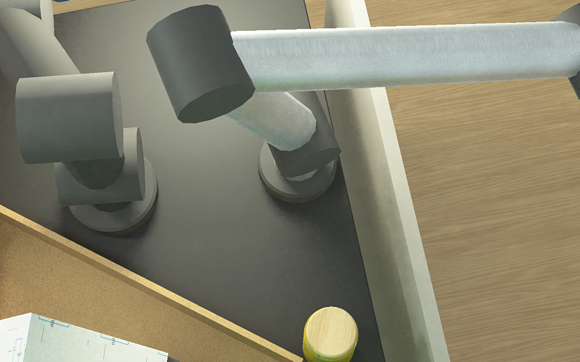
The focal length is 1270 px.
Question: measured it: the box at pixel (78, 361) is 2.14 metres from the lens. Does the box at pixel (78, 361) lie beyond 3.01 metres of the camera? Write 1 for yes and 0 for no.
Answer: 0

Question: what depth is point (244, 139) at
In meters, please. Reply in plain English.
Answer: 2.51 metres from the camera.

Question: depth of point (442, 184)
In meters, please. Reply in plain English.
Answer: The camera is 3.8 metres from point (442, 184).

